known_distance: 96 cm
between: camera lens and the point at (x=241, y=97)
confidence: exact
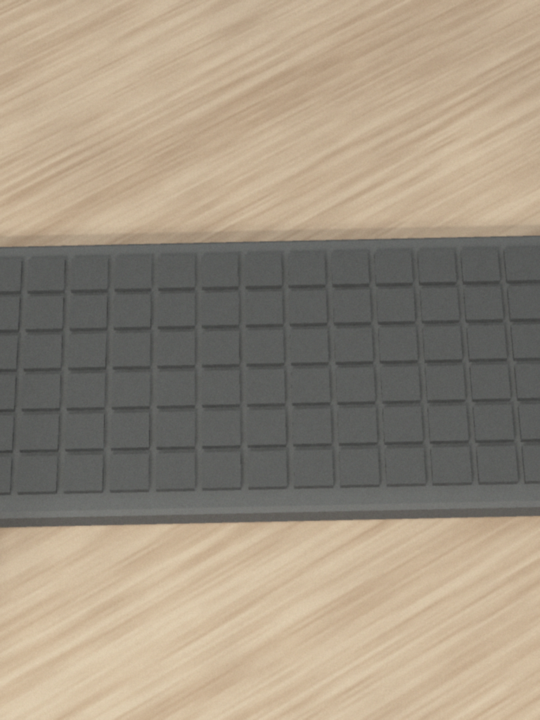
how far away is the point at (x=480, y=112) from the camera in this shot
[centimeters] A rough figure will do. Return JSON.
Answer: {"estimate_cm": 95}
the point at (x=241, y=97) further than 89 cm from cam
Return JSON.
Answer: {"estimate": true}
